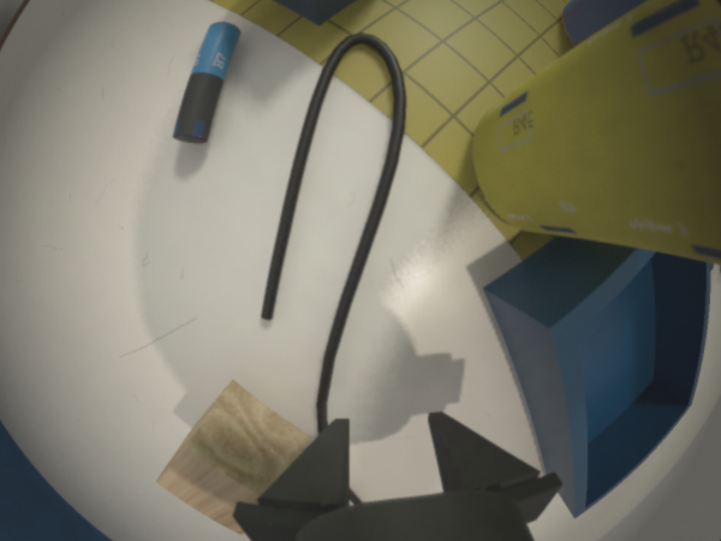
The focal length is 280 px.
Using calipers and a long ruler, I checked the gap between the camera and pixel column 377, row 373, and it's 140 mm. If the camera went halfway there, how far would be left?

70 mm

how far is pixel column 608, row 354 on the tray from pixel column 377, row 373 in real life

169 mm

